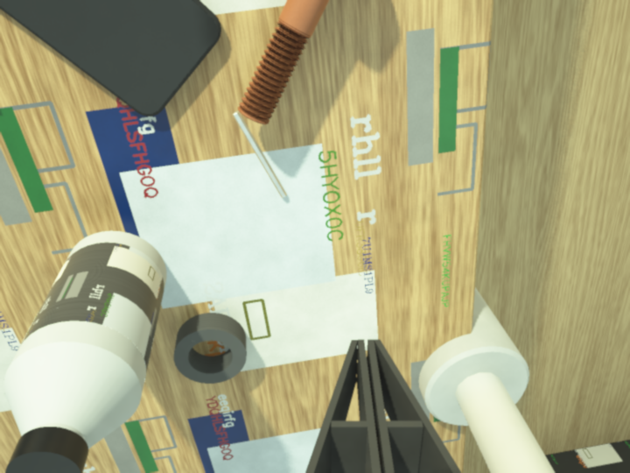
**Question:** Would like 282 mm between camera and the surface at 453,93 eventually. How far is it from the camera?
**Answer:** About 324 mm

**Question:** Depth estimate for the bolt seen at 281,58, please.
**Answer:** About 275 mm

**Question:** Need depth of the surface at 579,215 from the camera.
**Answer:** About 1256 mm

